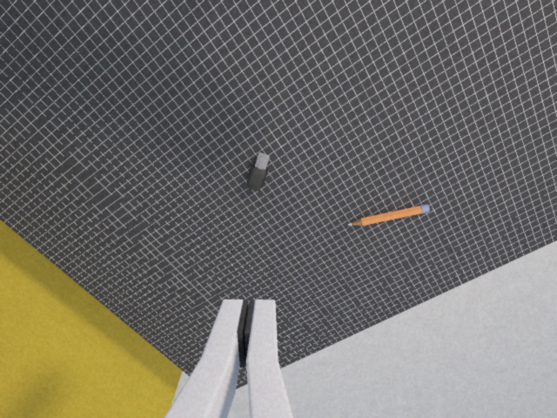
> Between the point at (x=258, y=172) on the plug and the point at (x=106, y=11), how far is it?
7.7 inches.
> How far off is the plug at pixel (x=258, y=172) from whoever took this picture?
11.8 inches.
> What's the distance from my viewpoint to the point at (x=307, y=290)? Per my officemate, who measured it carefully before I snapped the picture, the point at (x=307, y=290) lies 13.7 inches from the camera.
13.7 inches.
